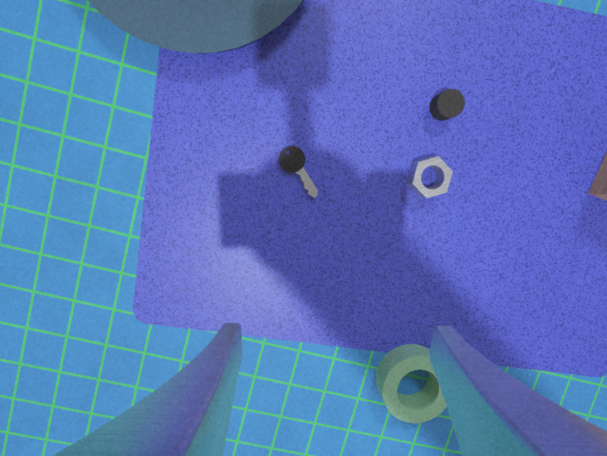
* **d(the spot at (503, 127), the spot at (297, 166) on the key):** 0.153 m
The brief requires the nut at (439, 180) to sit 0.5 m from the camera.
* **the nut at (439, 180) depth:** 0.26 m
